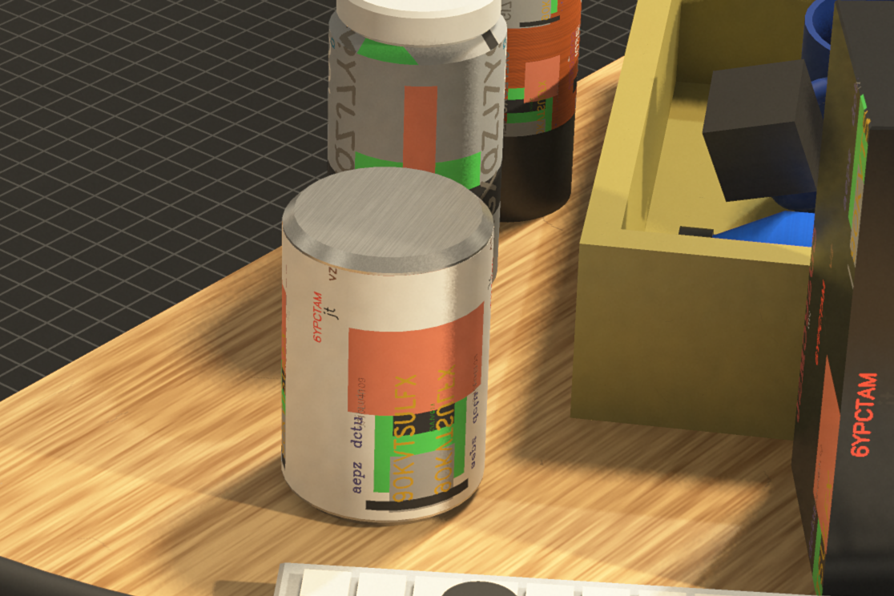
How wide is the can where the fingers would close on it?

73 millimetres

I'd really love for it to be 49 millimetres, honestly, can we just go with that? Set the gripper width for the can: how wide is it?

73 millimetres

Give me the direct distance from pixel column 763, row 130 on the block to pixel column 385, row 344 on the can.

213 millimetres

